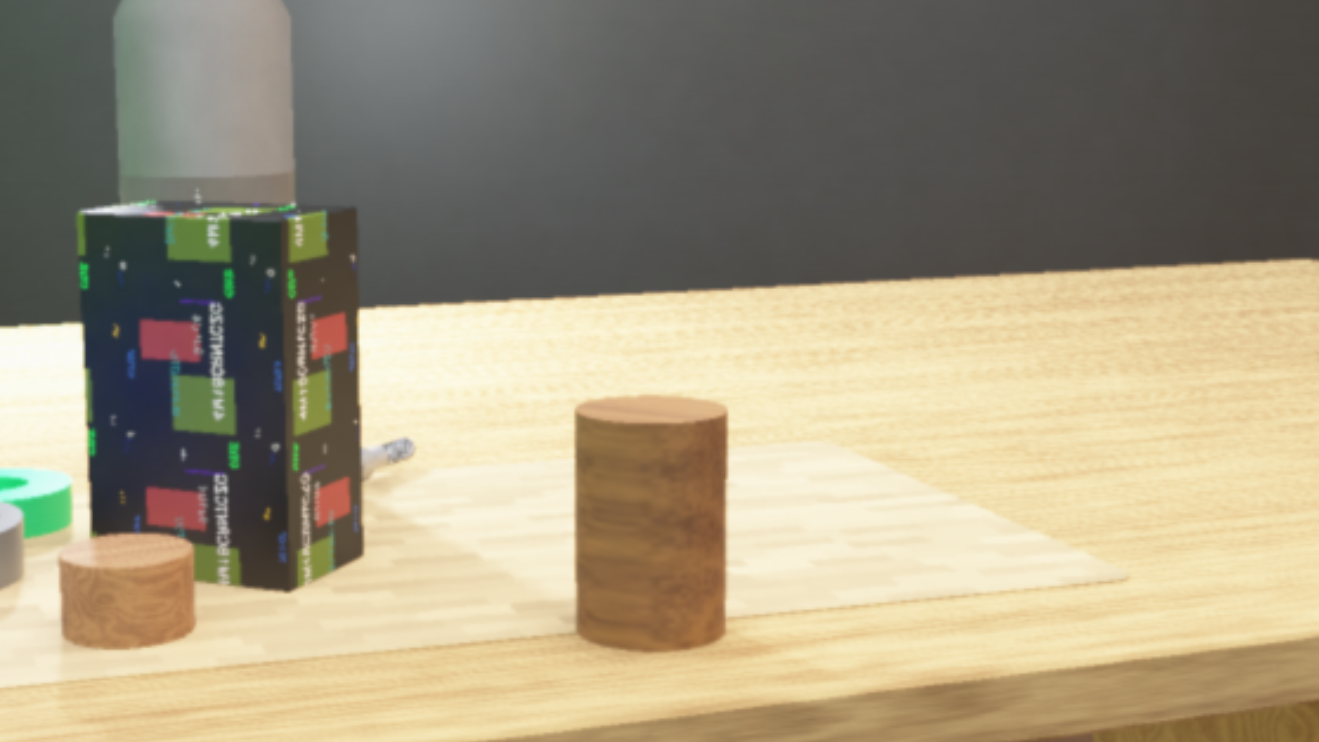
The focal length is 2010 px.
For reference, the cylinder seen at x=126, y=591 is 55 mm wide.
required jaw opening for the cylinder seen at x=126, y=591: 55 mm
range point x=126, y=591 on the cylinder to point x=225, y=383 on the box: 123 mm
